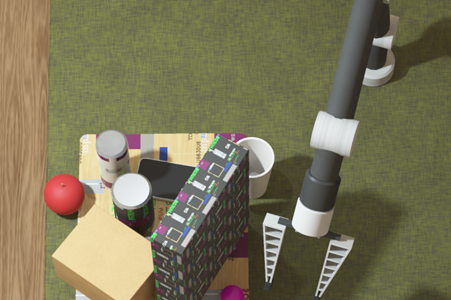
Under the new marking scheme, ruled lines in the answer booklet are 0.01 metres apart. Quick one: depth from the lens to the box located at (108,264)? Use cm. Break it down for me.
Physical size ≈ 16.9 cm
Edge pixels: (69, 235), (153, 293)
Size in the image = √((153 − 69)² + (293 − 235)²) = 102 px
Focal length ≈ 1970 px
Depth = focal length × physical size ÷ size in the image = 1970 × 16.9 ÷ 102 = 326.4 cm
